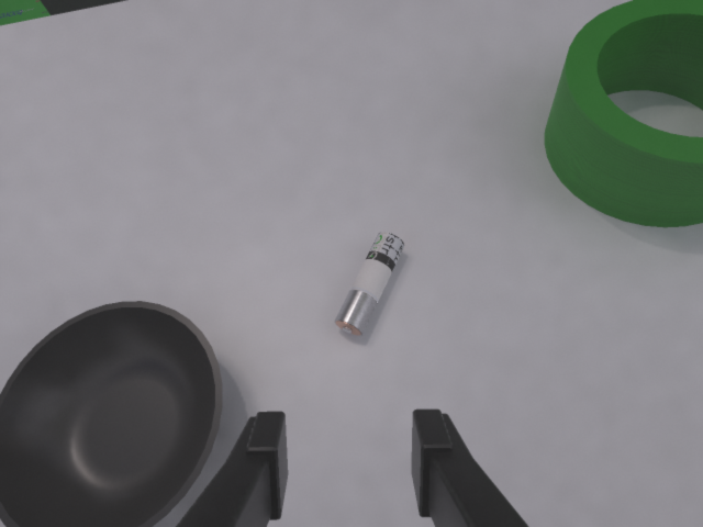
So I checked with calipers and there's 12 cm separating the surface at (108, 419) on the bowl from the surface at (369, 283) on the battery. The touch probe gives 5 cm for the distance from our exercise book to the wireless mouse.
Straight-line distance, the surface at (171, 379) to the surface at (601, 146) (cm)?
20

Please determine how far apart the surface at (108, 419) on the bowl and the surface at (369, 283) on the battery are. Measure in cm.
12

